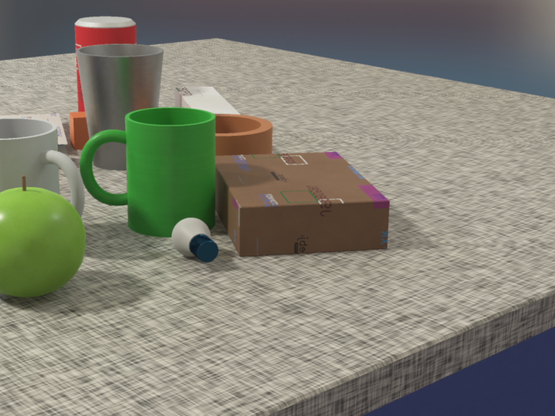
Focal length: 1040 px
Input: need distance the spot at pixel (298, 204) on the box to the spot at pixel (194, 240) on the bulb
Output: approx 8.3 cm
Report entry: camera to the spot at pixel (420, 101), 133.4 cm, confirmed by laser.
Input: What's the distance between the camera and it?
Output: I'll go with the given 133.4 cm.
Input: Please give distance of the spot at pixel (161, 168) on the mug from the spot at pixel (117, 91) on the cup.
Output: It comes to 19.6 cm.
